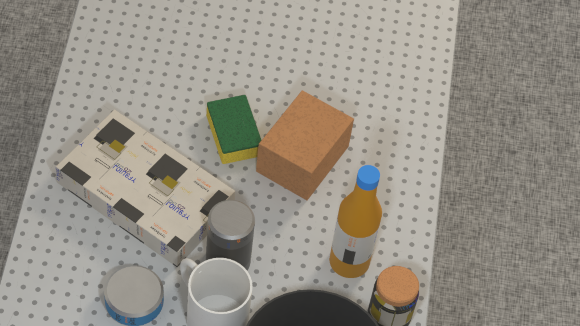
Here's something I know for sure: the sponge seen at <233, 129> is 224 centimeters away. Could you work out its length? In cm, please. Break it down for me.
Depth ≈ 224.0 cm (from the question)
Edges: (224, 98), (244, 159)
Span in the image = sqrt((244 - 224)^2 + (159 - 98)^2) = 64 px
Focal length ≈ 1460 px
Physical span = depth * span in the image / focal length = 224.0 * 64 / 1460 = 9.8 cm
